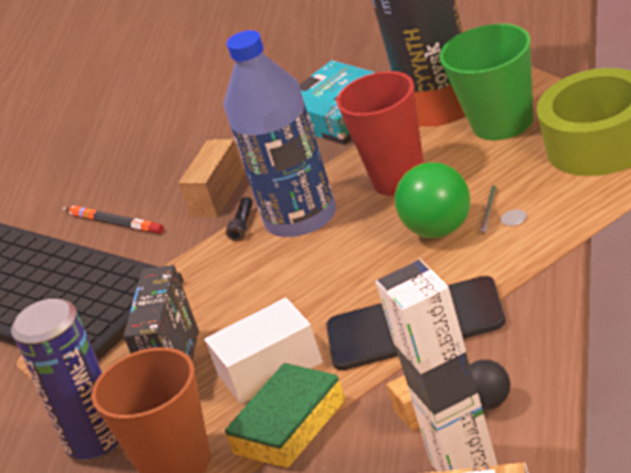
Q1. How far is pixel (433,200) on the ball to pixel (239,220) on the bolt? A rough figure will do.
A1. around 21 centimetres

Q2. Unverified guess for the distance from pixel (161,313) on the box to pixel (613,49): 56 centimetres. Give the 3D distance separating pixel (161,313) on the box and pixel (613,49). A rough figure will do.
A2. around 220 centimetres

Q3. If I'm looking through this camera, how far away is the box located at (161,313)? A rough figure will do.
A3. around 160 centimetres

